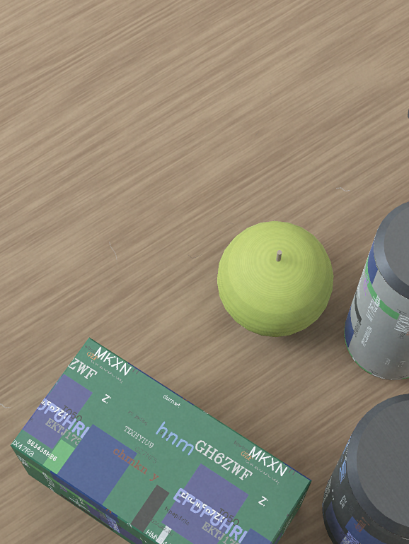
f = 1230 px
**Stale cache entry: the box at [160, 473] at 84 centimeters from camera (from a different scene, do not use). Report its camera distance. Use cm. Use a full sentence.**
Relative to the camera, the box at [160, 473] sits at a depth of 59.3 centimeters.

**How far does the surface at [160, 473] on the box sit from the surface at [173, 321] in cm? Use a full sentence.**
Taking depth into account, the surface at [160, 473] on the box and the surface at [173, 321] are 12.4 centimeters apart.

